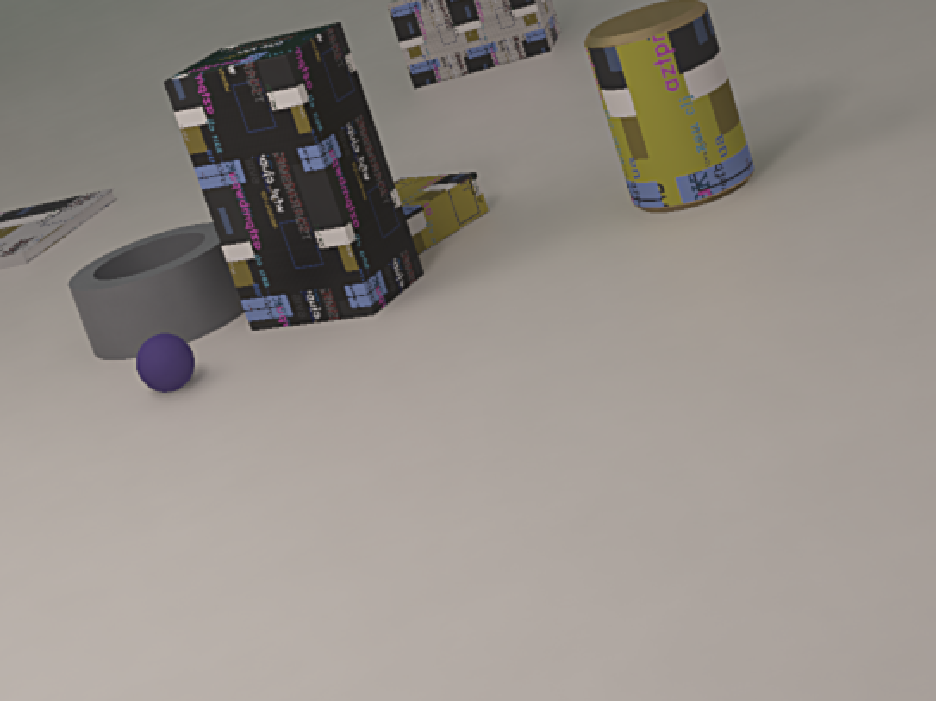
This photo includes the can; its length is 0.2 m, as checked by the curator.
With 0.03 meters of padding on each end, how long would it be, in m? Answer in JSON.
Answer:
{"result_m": 0.26}
